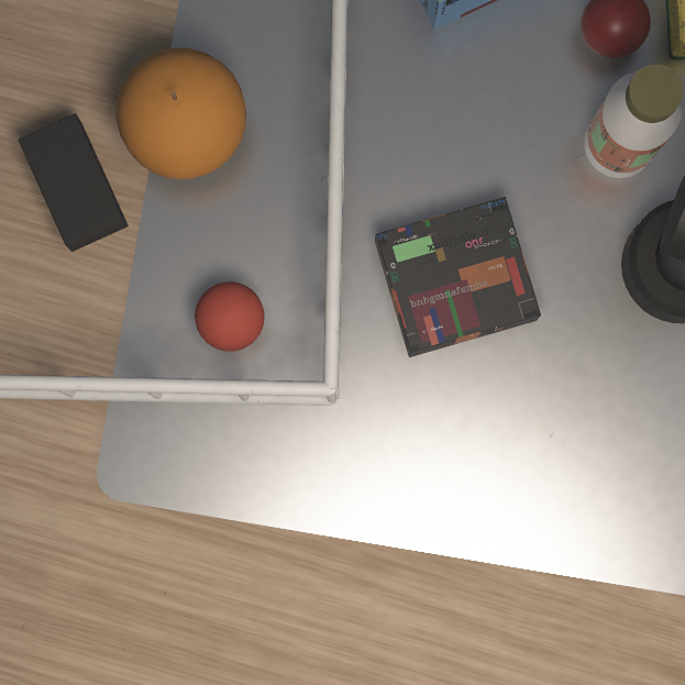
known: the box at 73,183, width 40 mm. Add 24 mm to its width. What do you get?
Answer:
64 mm.
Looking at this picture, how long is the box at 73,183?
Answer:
77 mm.
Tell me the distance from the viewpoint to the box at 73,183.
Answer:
1002 mm.
